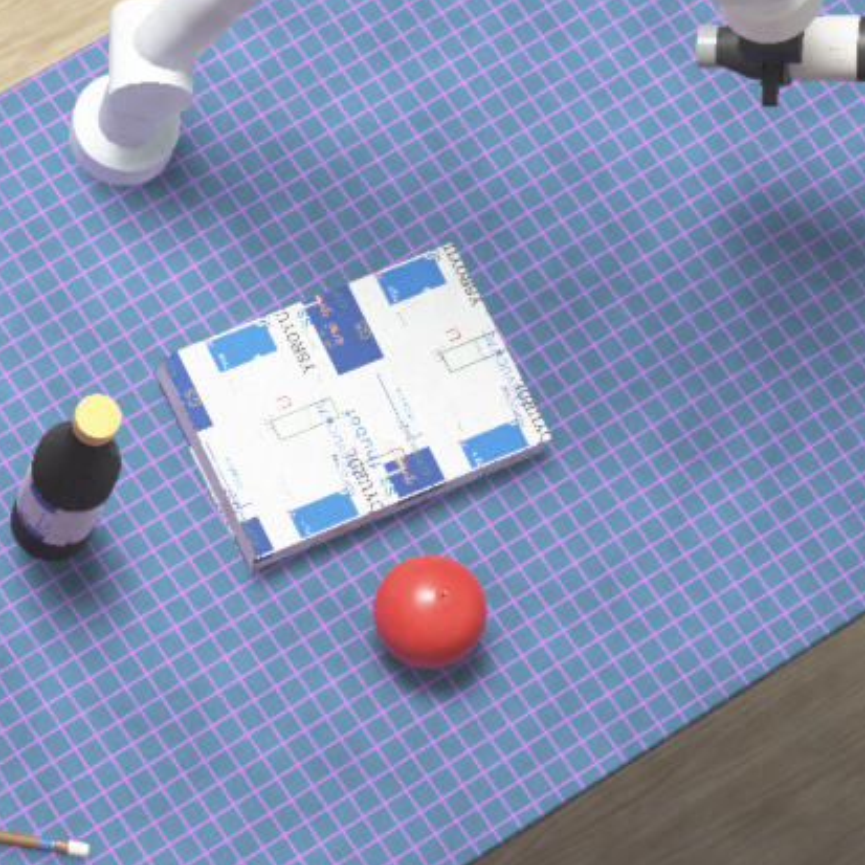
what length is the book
25 cm
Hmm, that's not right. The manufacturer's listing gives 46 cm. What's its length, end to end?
46 cm
